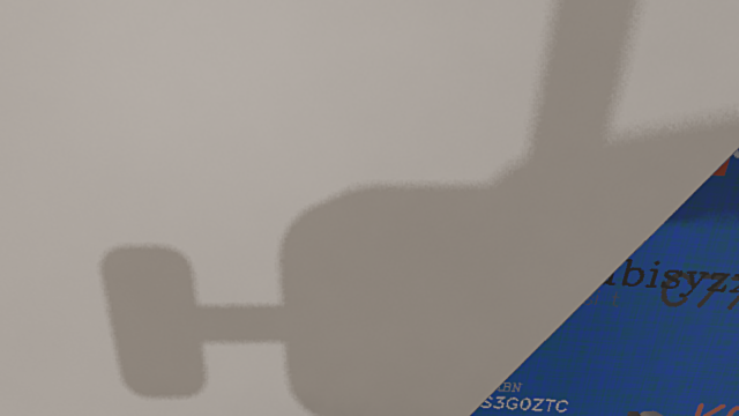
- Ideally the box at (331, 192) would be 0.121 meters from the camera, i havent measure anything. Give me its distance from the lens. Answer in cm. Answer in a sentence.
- The box at (331, 192) sits about 13 centimetres away.
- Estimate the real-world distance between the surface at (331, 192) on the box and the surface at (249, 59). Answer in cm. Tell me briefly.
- Around 3.2 centimetres.
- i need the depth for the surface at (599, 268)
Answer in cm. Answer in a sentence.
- I'd estimate 13.8 centimetres.
